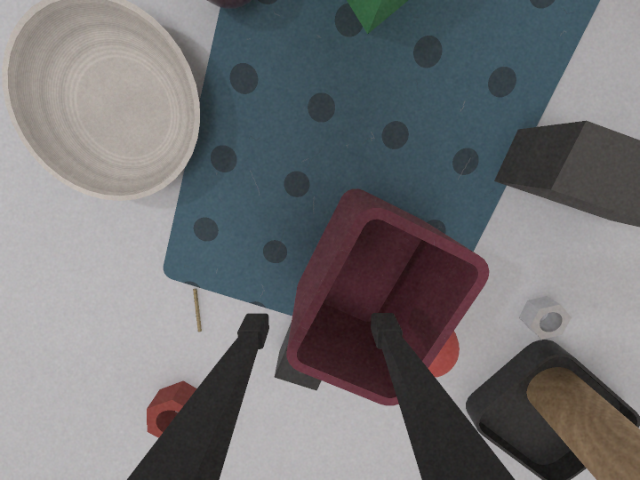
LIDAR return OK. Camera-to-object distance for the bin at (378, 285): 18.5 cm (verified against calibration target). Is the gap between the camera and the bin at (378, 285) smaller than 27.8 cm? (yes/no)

yes

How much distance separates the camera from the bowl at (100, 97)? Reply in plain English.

15.5 cm.

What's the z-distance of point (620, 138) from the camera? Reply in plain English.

The depth is 12.4 cm.

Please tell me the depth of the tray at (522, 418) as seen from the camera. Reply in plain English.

21.5 cm from the camera.

